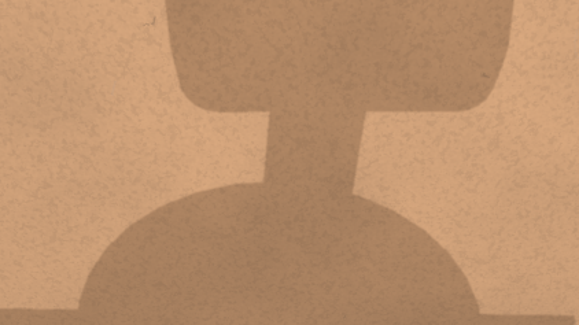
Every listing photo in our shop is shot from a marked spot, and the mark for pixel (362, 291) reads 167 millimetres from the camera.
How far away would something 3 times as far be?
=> It works out to 501 millimetres.
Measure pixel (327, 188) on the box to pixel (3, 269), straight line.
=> Straight line: 77 millimetres.
